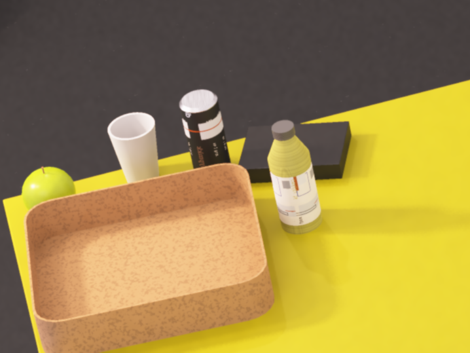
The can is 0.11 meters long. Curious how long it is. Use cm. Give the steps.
Physical span = 11.0 cm, as given
So the length is 11.0 cm.
